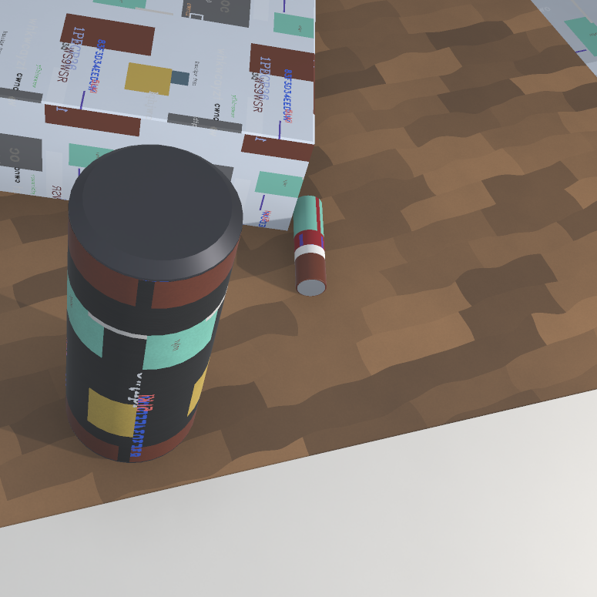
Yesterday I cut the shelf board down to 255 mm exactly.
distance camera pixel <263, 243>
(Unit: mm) About 455 mm.
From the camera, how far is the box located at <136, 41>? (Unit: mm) About 426 mm.
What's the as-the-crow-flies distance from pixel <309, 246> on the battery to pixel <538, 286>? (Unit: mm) About 120 mm.
